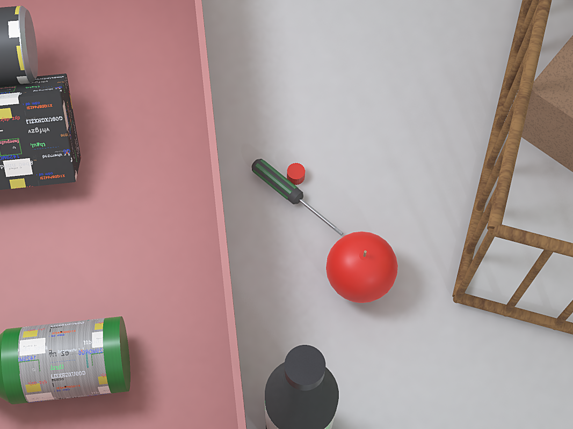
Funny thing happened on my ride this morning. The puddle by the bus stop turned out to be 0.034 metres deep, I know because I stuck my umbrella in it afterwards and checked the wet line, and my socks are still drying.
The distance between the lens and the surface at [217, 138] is 1.07 metres.
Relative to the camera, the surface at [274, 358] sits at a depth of 0.979 metres.
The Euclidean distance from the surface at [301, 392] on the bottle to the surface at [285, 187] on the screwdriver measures 0.316 metres.
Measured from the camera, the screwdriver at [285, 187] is 1.03 metres away.
